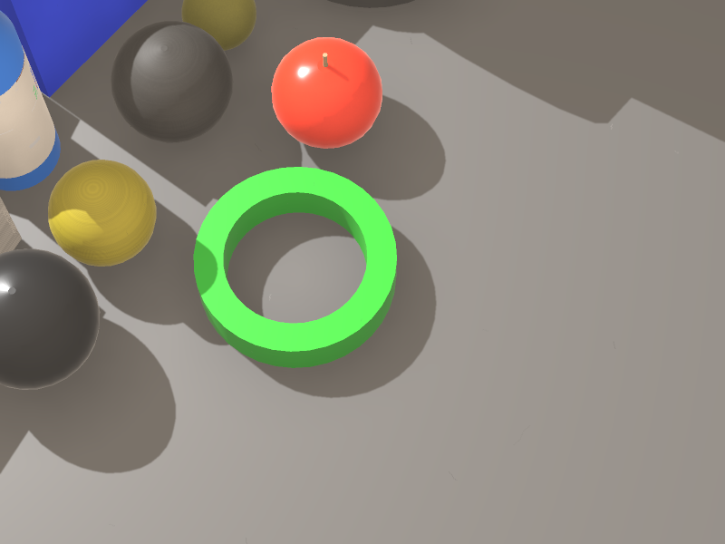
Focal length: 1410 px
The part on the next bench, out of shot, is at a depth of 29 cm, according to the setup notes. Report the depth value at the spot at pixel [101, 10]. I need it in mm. 803
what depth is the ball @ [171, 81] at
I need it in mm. 744
